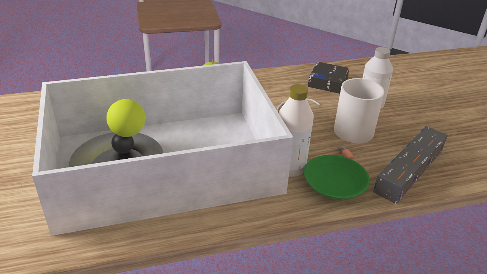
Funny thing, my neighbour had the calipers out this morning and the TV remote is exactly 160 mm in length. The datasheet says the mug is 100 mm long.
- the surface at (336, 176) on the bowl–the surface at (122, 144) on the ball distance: 300 mm.
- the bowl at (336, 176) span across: 87 mm.
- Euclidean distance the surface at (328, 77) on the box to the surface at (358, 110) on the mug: 166 mm.
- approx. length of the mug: 100 mm.
